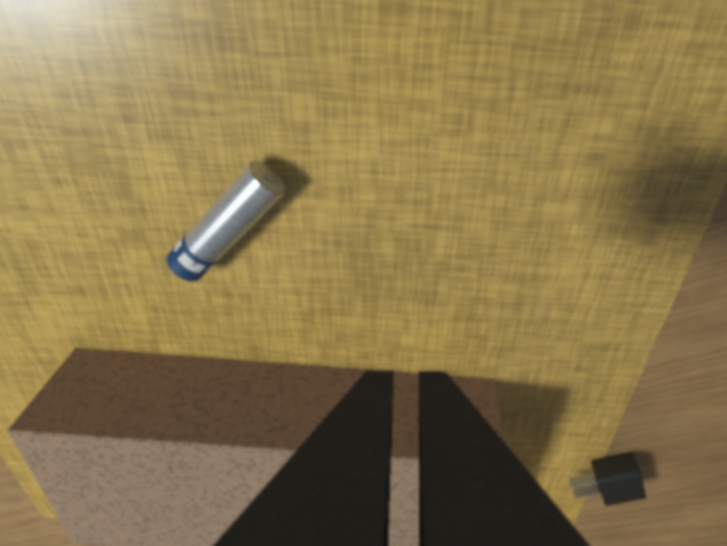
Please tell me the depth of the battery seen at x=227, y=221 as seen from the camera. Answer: ~0.214 m
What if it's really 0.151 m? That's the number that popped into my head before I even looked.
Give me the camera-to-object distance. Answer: ~0.214 m
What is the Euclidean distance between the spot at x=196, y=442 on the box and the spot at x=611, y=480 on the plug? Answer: ~0.245 m
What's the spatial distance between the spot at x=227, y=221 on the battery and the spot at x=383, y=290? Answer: ~0.083 m
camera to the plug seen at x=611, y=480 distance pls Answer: ~0.296 m
